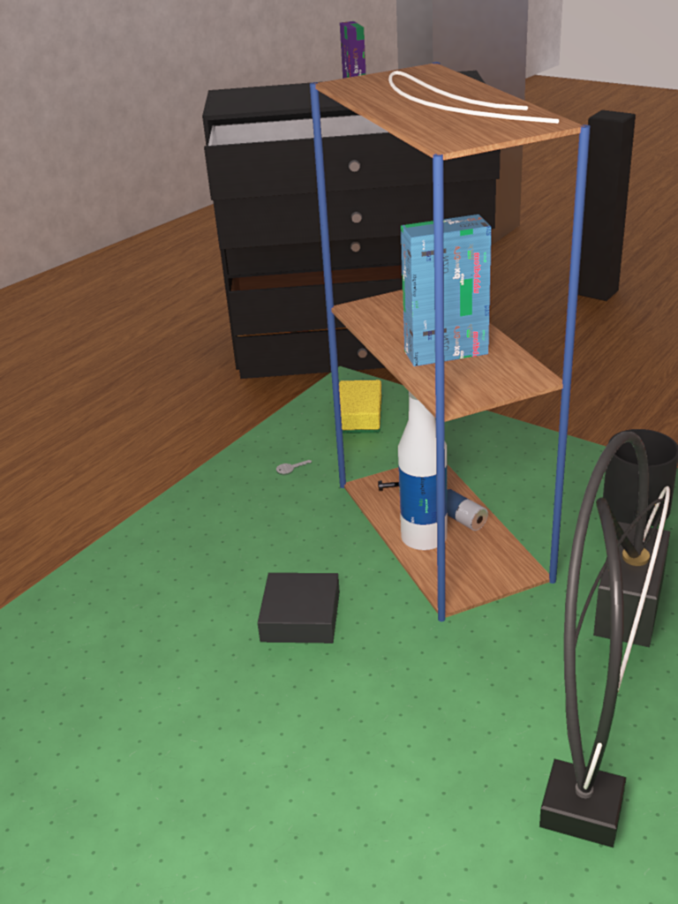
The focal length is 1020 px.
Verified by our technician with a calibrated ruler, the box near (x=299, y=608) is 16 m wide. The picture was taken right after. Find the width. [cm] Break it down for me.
16 m can't be right, so I'll go by the picture.
Depth ≈ 119.5 cm
Edges: (261, 607), (337, 608)
Apparent span = √((337 − 261)² + (608 − 607)²) = 76 px
Real span = depth × apparent span ÷ focal length = 119.5 × 76 ÷ 1020 = 8.9 cm
